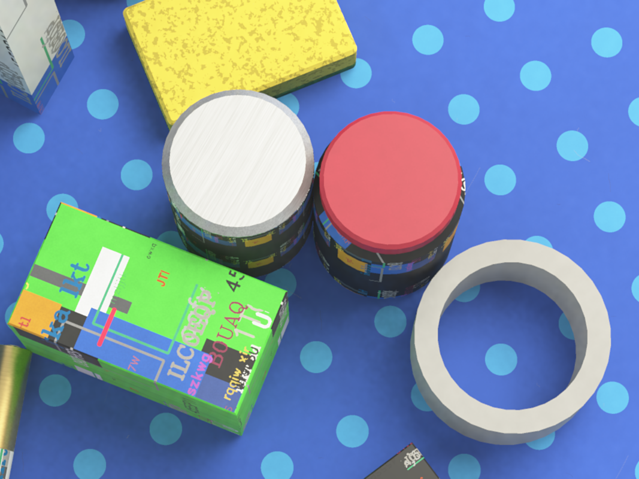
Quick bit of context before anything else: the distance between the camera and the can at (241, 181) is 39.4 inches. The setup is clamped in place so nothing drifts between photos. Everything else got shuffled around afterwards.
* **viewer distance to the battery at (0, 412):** 41.9 inches.
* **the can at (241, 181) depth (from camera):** 39.4 inches.
